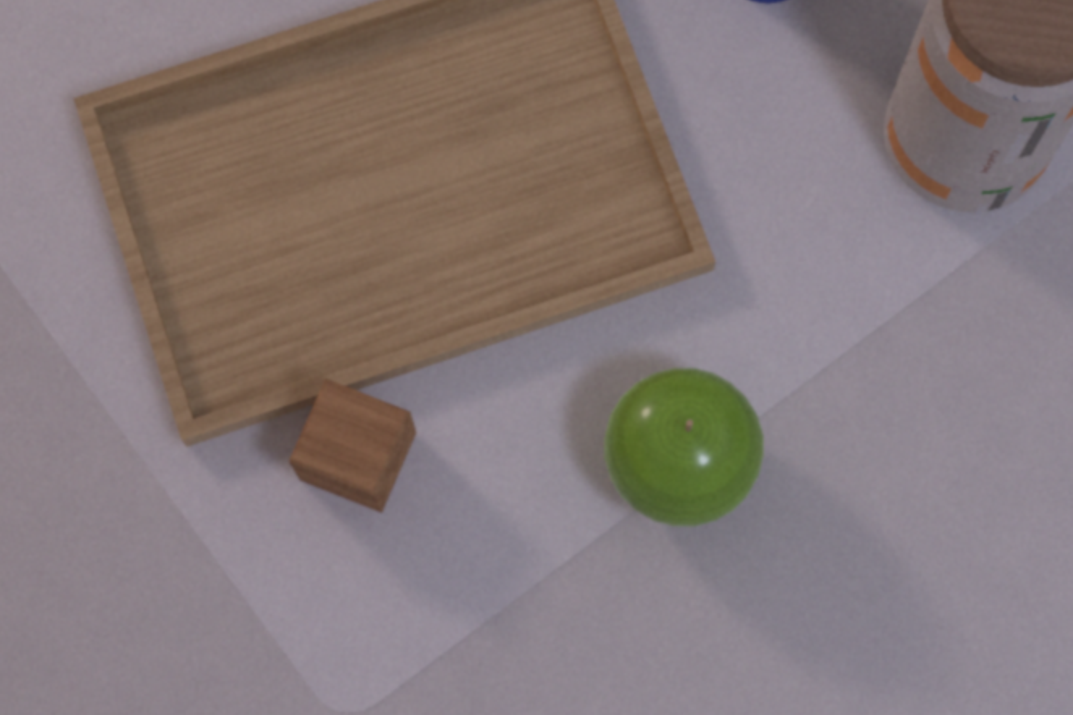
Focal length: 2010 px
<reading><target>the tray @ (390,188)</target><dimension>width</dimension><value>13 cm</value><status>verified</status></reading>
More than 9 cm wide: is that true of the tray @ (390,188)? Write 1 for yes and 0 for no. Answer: 1
